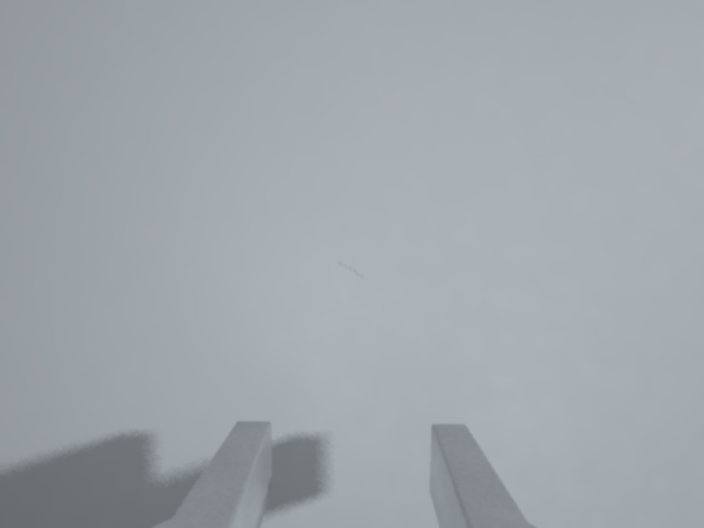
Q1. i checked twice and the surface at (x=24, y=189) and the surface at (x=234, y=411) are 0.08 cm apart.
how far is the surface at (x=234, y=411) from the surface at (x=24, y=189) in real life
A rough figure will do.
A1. It looks closer to 0.08m, so I'd double-check that 0.08 cm.

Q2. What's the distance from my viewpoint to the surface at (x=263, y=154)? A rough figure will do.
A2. 0.12m

